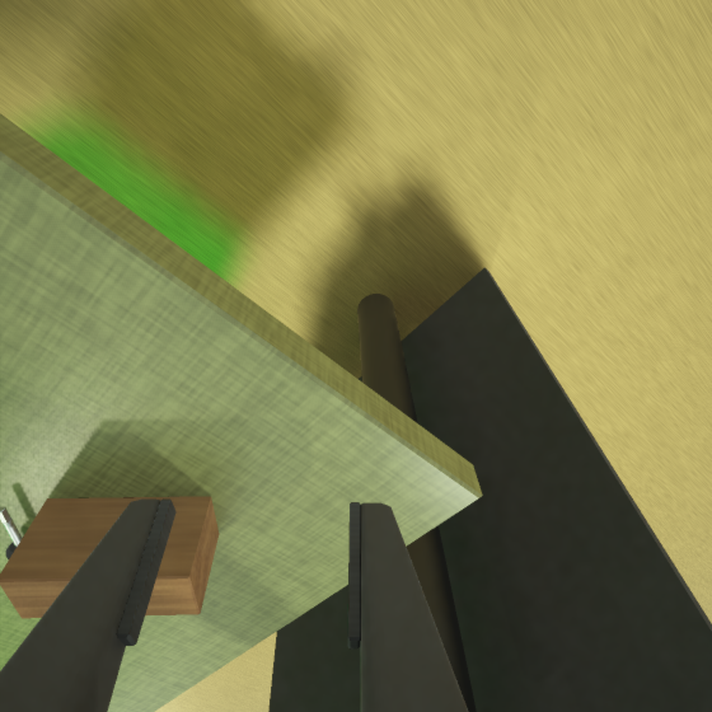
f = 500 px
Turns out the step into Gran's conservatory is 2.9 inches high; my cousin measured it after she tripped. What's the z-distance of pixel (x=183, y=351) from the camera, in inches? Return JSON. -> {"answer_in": 9.4}
